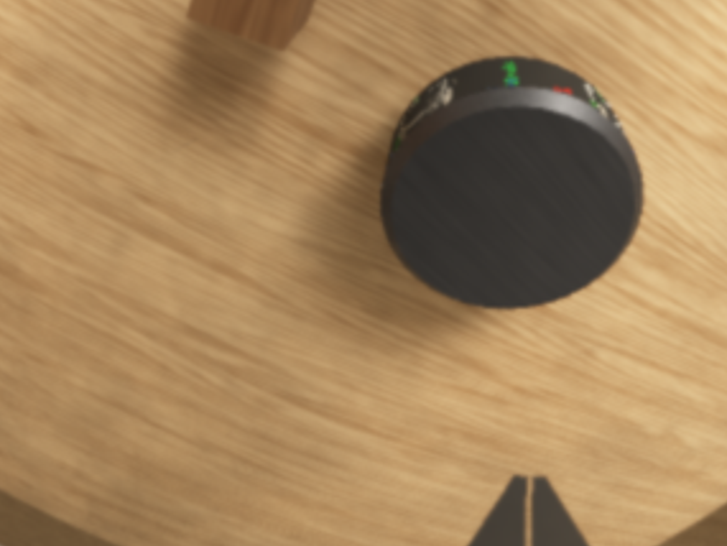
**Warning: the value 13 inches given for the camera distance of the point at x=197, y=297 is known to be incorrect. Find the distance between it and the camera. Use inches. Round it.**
11 inches

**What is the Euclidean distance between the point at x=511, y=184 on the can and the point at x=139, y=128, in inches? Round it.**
6 inches

